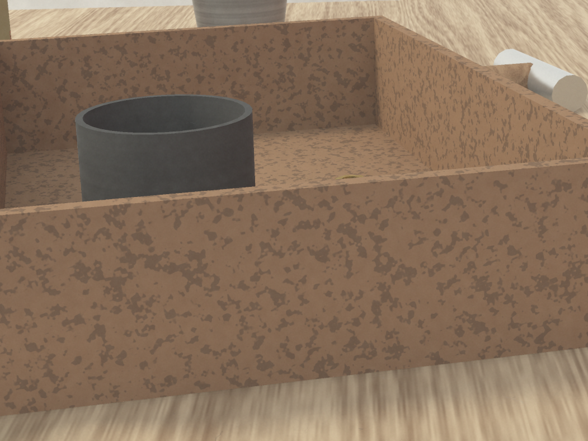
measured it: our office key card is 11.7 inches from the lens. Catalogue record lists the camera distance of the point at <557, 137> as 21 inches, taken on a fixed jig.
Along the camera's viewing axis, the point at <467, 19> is 49.7 inches out.
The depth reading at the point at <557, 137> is 21 inches.
